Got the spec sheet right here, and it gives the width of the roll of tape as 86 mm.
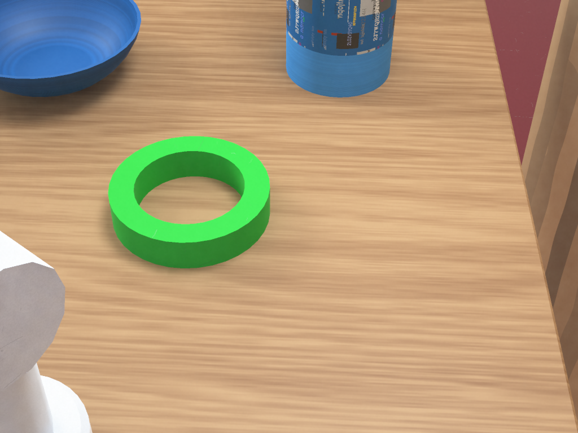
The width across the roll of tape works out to 86 mm.
